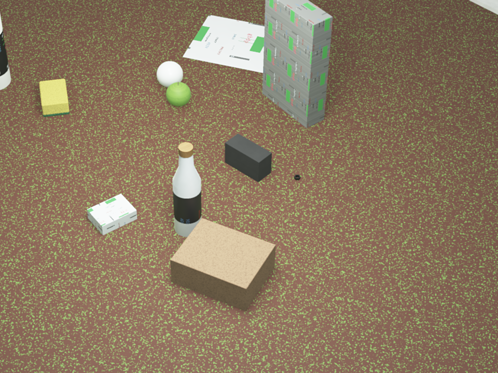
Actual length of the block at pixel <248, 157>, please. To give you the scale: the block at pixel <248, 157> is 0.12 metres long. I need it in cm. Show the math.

Real size = 12.0 cm (given)
So the length is 12.0 cm.
